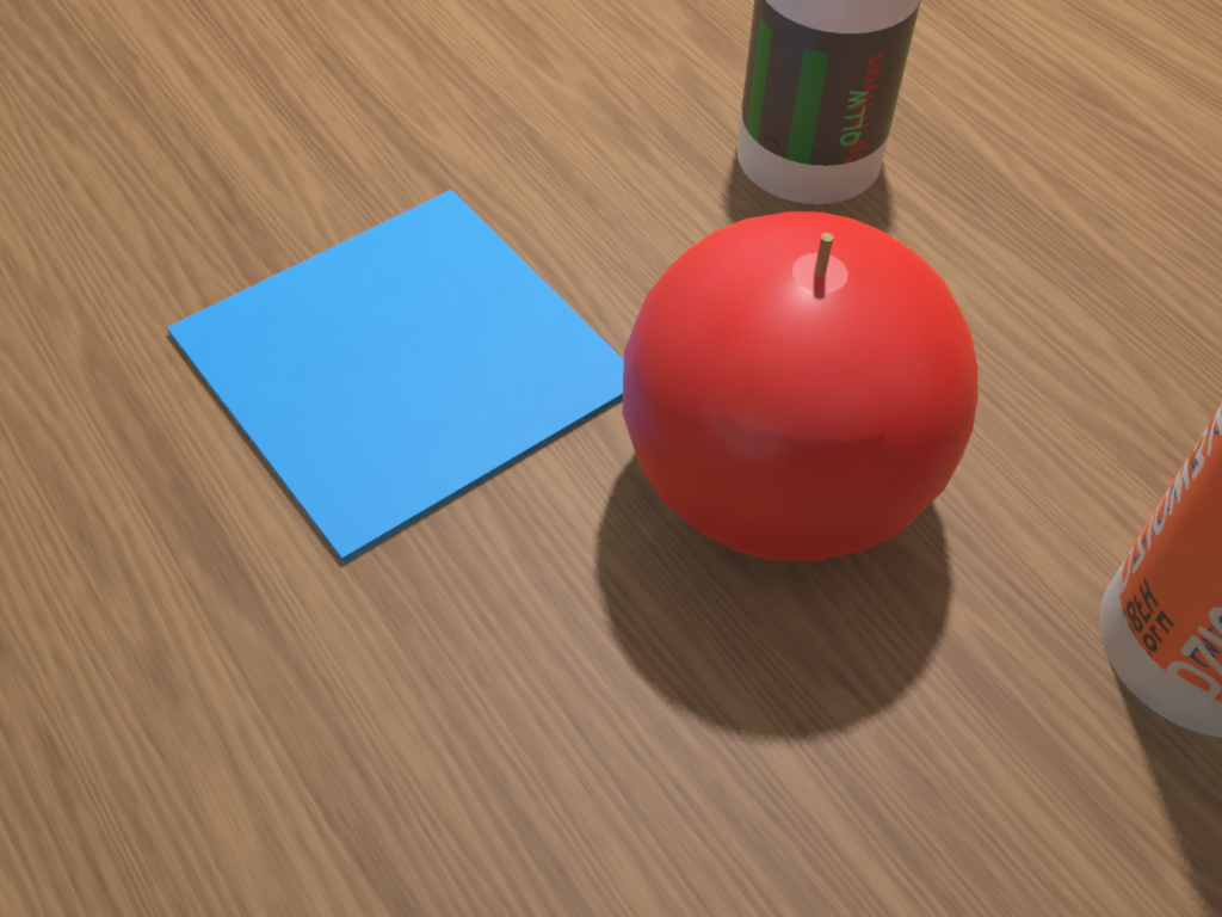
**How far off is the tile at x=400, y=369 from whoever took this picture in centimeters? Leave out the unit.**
35.3

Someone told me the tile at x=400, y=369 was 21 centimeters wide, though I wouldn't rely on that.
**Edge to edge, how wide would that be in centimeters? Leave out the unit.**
9.3

